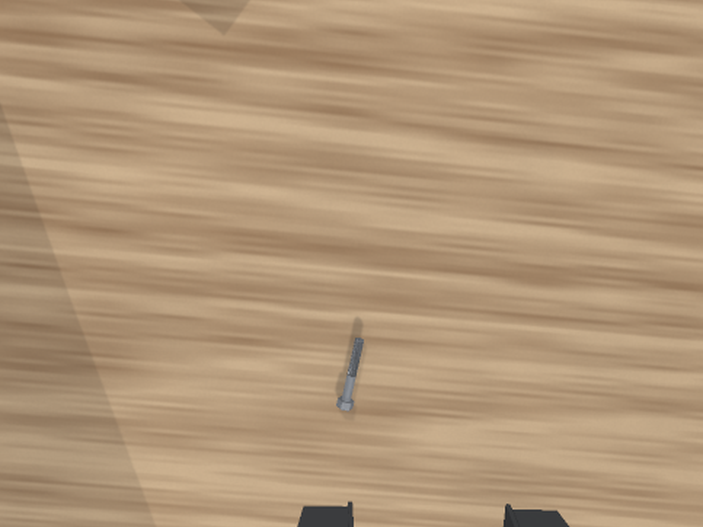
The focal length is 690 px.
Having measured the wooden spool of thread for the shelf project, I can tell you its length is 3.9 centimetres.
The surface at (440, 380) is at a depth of 22.3 centimetres.
